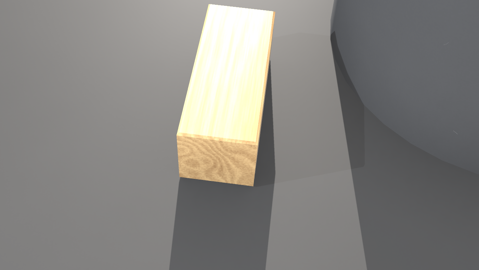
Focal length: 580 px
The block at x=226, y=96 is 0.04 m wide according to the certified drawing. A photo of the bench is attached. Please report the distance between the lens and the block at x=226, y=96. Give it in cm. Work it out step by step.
True size ≈ 4.0 cm, as given
Opposite edges: (187, 89), (264, 99)
Apparent size = sqrt((264 - 187)^2 + (99 - 89)^2) = 78 px
Distance = focal length * true size / apparent size = 580 * 4.0 / 78 = 29.7 cm
